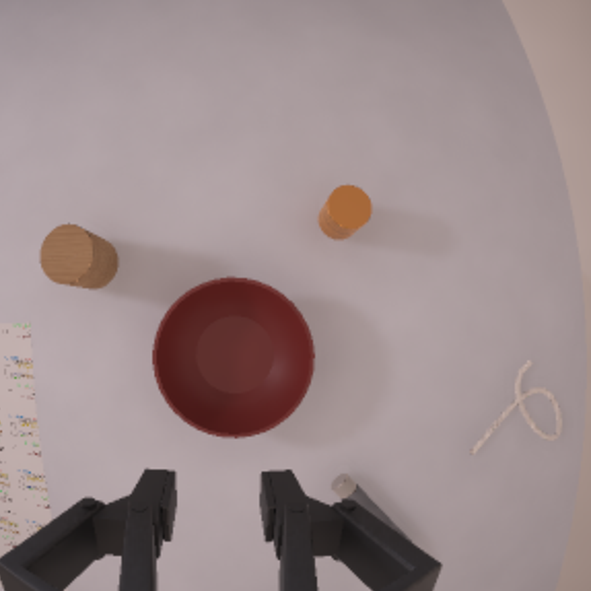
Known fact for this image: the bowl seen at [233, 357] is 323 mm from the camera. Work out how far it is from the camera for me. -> 323 mm
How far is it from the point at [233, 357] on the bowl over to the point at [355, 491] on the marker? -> ~151 mm
